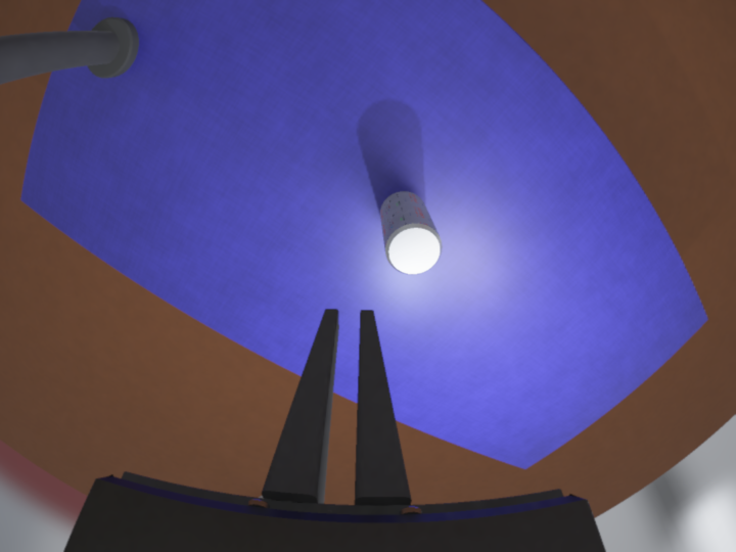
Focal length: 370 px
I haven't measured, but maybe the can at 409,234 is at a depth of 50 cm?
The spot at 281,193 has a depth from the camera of 50.4 cm.
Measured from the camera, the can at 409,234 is 40.8 cm away.
